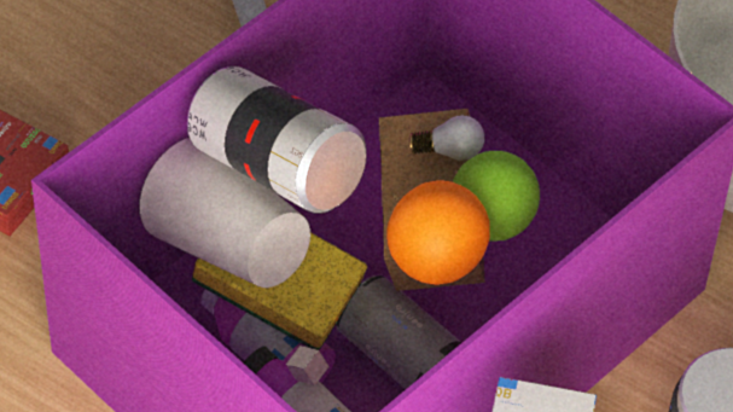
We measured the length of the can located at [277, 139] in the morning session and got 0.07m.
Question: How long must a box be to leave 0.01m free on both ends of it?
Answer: 0.09m

